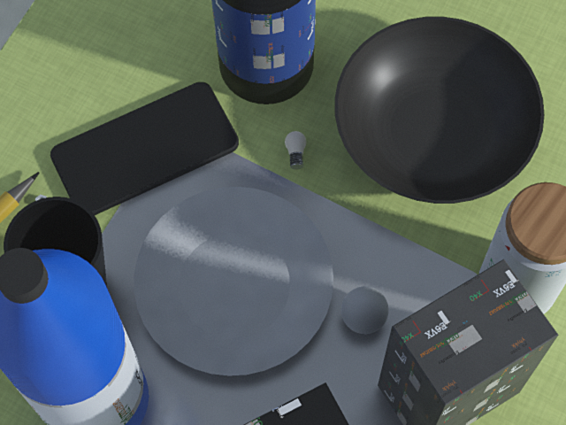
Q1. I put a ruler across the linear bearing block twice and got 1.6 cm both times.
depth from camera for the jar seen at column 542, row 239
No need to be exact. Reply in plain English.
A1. The jar seen at column 542, row 239 has a depth from the camera of 92 cm.

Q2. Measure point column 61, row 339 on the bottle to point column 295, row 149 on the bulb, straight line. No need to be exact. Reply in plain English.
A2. A string stretched from point column 61, row 339 on the bottle to point column 295, row 149 on the bulb would measure 37 cm.

